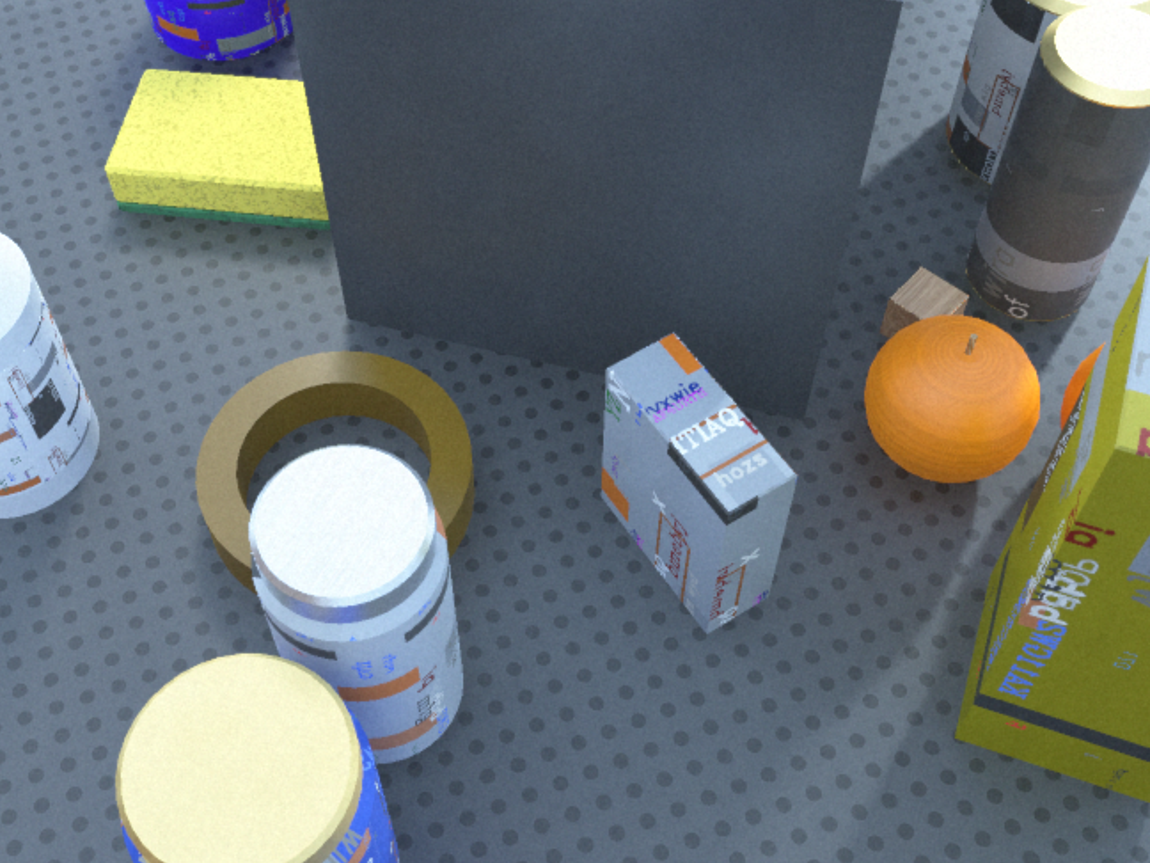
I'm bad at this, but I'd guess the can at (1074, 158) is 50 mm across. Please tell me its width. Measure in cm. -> I'd estimate 5.2 centimetres.
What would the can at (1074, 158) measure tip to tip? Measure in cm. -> It's 13.6 centimetres long.
